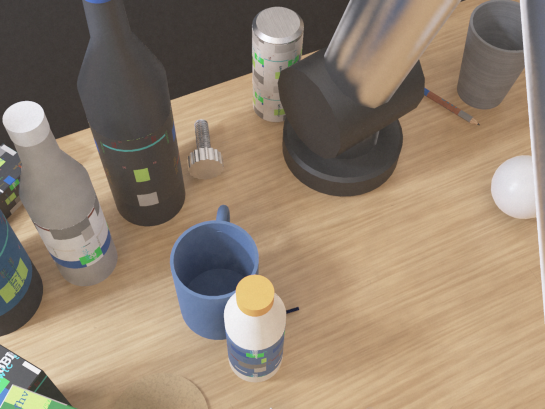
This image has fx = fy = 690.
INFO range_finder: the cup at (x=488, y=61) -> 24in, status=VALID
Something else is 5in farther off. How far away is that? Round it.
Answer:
29in
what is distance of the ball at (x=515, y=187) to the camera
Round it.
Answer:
22in
